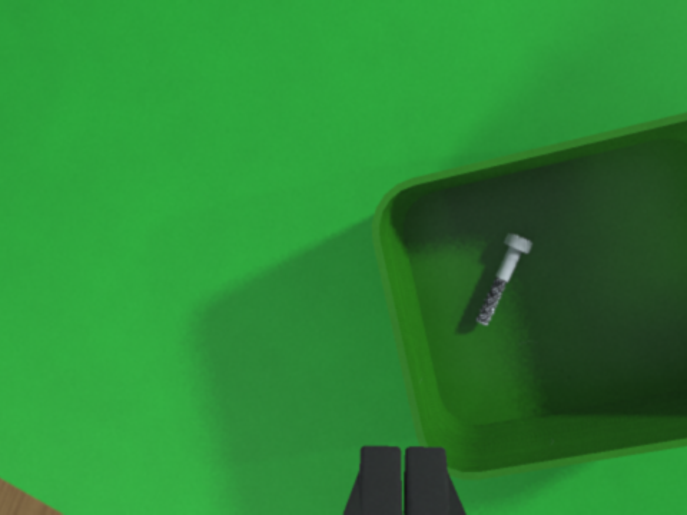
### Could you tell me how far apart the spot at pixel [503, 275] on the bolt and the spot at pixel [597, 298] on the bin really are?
4.3 centimeters or so.

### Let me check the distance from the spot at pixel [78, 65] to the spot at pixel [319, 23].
12.4 centimeters

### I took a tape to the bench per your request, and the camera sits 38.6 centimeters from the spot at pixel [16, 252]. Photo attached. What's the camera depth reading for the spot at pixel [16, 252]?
38.6 centimeters from the camera.

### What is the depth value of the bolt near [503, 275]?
The depth is 32.3 centimeters.

